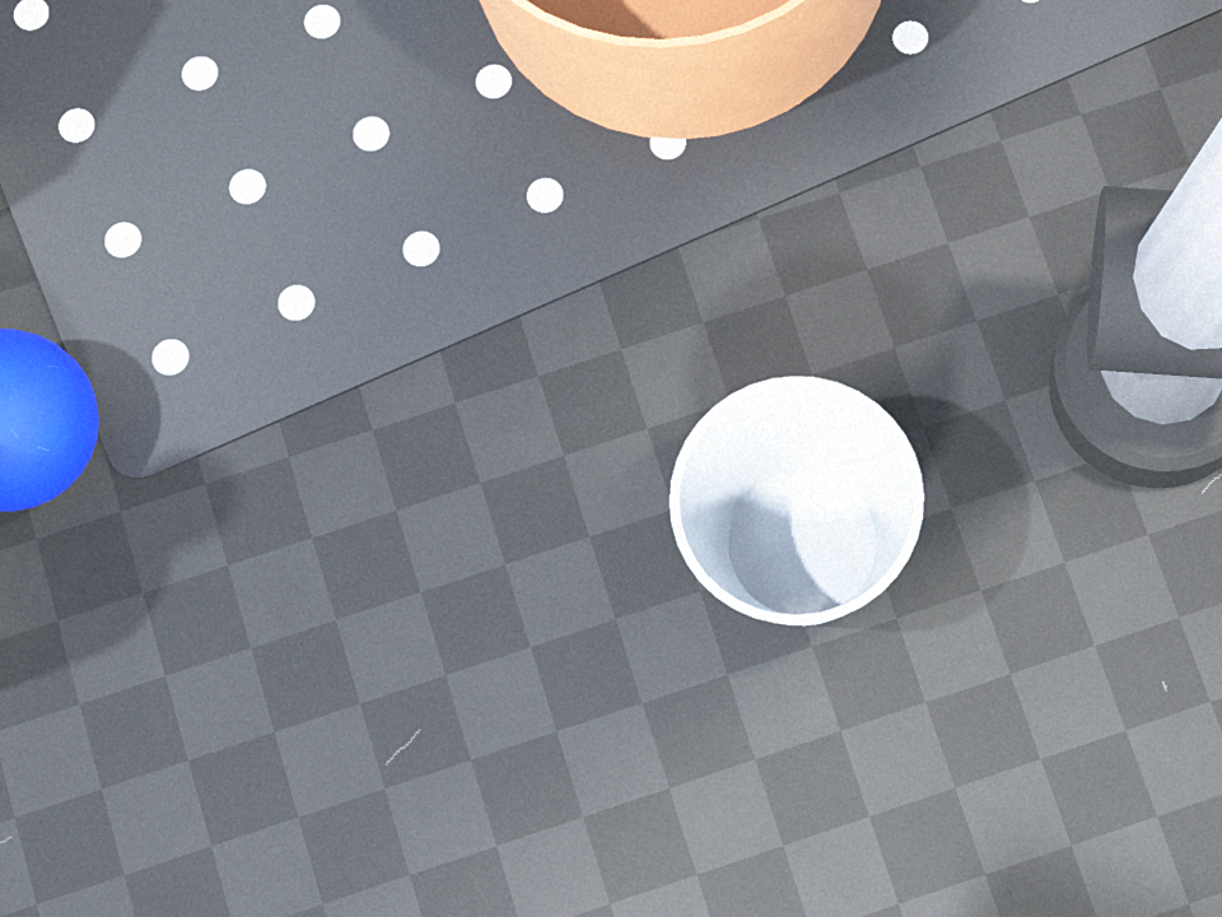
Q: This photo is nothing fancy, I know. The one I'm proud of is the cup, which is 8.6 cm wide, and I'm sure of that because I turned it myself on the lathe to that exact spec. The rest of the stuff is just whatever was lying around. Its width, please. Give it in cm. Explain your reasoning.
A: Physical size = 8.6 cm (from the question)
There's nothing to calculate: the width is 8.6 cm.
